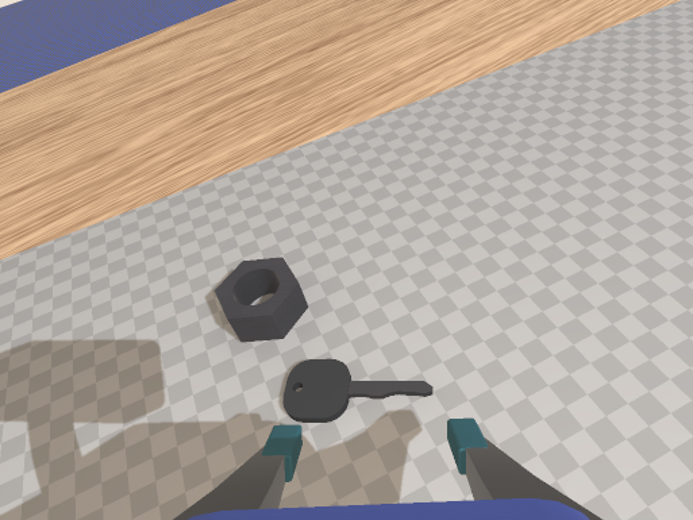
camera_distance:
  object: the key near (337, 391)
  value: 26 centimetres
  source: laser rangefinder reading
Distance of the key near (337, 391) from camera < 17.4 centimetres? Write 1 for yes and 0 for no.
0
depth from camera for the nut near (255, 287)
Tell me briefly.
Depth: 31.6 centimetres.
